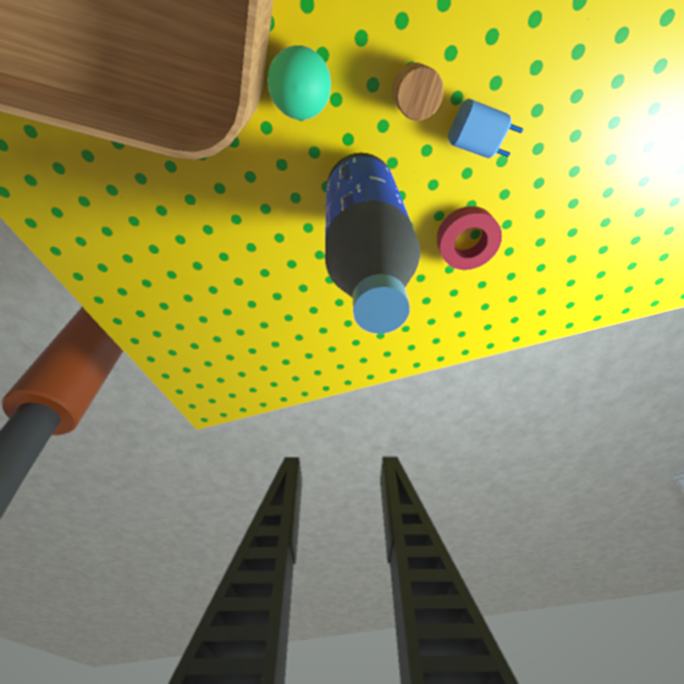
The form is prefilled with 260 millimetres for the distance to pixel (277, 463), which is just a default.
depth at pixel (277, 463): 2067 millimetres
